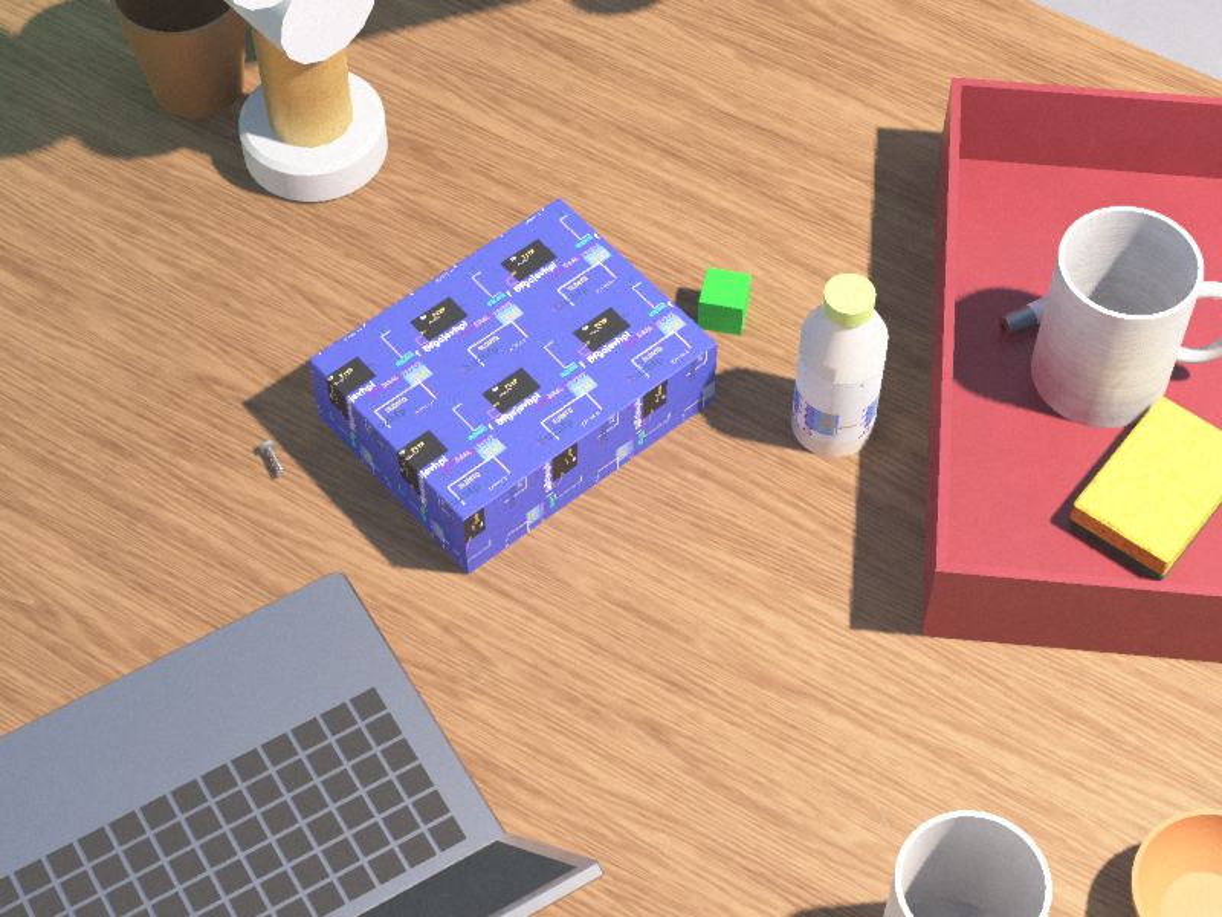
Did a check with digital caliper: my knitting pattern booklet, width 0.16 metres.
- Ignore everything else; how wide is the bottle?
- about 0.05 metres
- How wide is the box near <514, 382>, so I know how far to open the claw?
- about 0.21 metres
